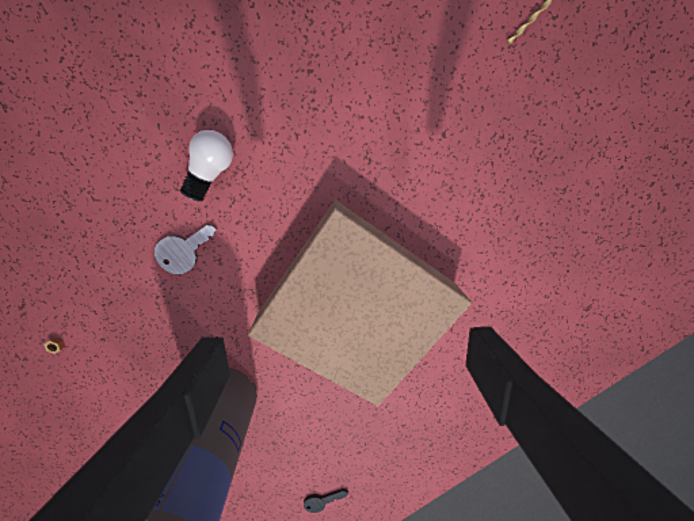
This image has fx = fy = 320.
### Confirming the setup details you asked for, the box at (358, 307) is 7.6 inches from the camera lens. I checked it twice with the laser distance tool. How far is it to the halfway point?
3.8 inches.

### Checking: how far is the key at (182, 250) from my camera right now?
8.1 inches.

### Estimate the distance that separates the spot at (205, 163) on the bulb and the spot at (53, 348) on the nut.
7.4 inches.

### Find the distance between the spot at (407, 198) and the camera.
8 inches.

